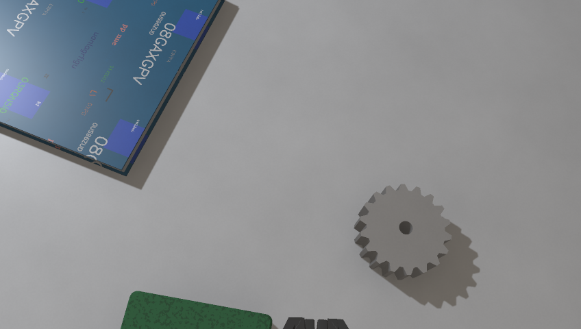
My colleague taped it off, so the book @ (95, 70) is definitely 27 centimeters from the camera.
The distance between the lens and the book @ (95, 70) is 27 centimeters.
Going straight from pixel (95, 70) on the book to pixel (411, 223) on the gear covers 19.1 centimeters.
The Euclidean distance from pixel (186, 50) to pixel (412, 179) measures 14.9 centimeters.
